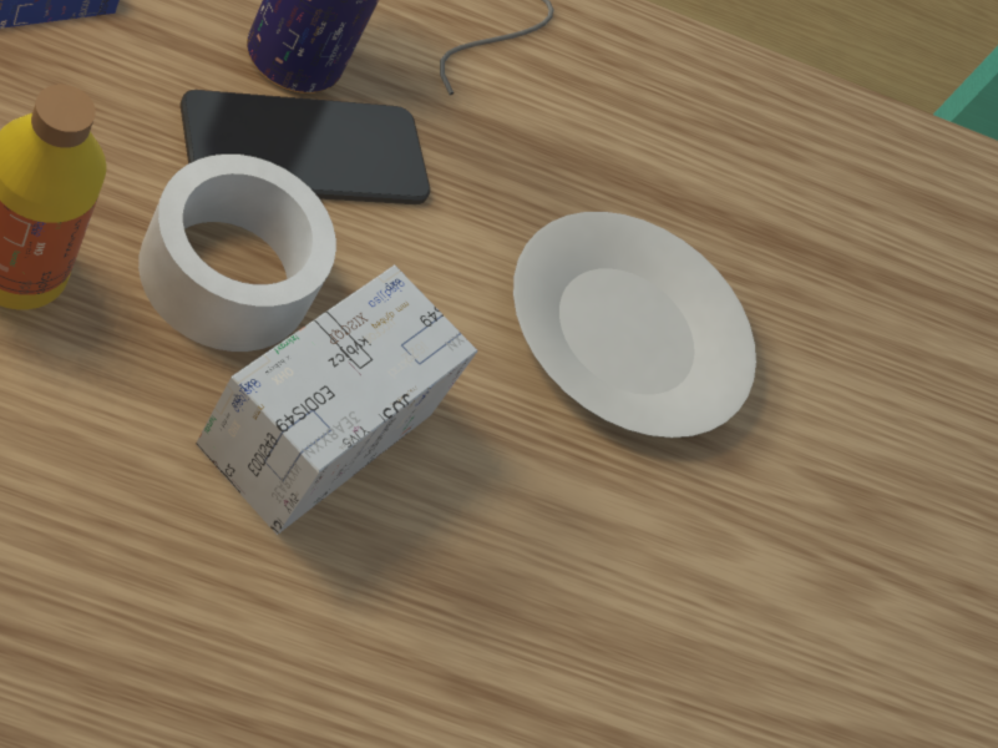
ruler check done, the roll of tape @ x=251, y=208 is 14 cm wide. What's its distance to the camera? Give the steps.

Actual size ~ 14.0 cm (your figure)
Edge pixels: (154, 212), (317, 294)
Size in pixels = sqrt((317 - 154)**2 + (294 - 212)**2) = 182 px
Focal length ~ 1720 px
Distance from the camera = focal length * actual size / size in pixels = 1720 * 14.0 / 182 = 132.3 cm
